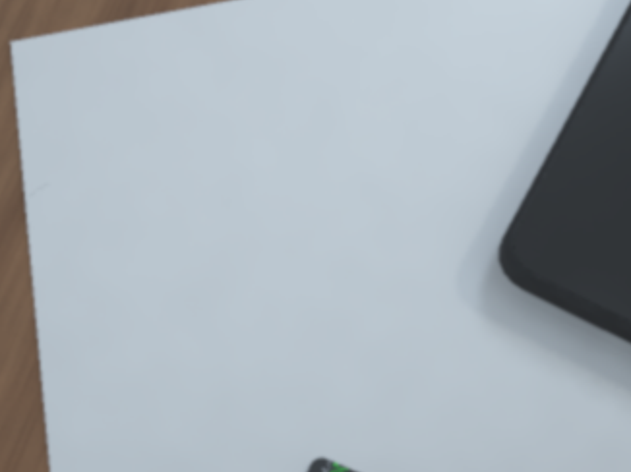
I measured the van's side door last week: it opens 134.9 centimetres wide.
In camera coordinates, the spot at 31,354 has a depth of 18.3 centimetres.
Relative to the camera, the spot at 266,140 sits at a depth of 21.4 centimetres.
